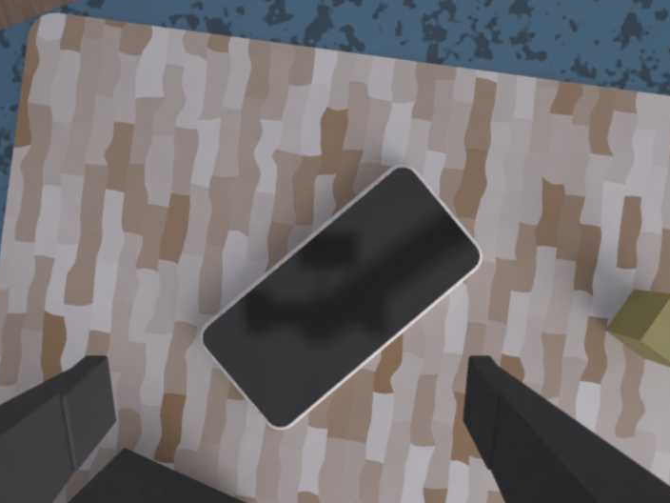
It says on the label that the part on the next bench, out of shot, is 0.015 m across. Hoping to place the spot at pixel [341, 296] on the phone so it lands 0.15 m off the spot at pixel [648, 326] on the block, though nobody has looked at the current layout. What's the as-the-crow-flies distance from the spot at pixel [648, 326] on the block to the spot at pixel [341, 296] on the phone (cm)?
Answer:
About 14.6 cm
